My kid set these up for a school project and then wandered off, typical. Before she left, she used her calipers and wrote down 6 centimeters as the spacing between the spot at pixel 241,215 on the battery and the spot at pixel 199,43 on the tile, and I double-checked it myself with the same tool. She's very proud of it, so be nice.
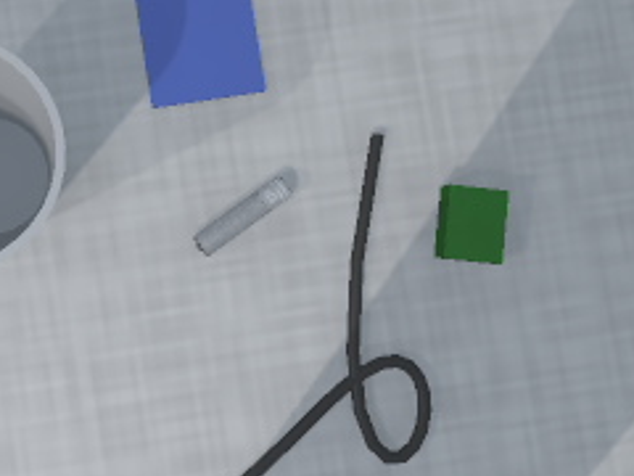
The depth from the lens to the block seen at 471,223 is 32 centimeters.
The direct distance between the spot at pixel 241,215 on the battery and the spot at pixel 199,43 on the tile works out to 6 centimeters.
